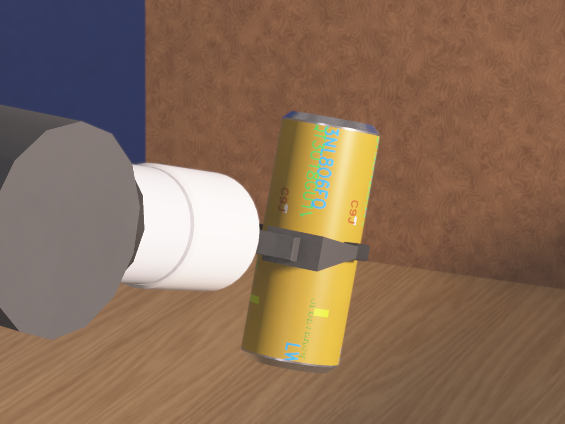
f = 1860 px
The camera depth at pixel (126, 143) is 4053 millimeters.
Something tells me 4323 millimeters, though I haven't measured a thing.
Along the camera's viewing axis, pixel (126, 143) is 4053 millimeters out.
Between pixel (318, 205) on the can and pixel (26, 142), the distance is 298 millimeters.
